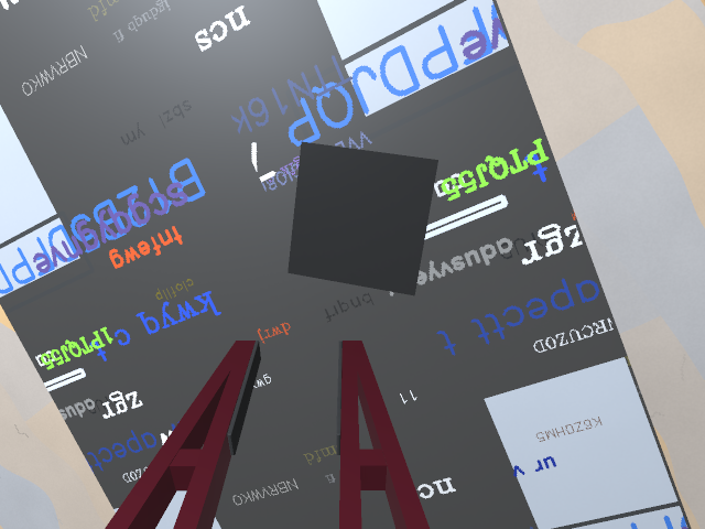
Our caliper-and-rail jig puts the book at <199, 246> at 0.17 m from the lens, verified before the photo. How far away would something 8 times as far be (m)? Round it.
1.36
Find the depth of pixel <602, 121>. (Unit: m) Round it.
0.17
